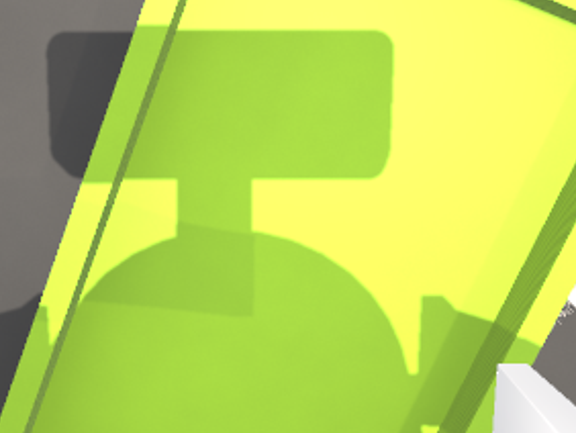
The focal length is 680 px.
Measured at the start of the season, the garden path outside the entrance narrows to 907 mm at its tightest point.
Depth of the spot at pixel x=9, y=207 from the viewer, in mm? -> 194 mm from the camera.
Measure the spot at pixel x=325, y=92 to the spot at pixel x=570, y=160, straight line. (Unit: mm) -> Straight line: 70 mm.
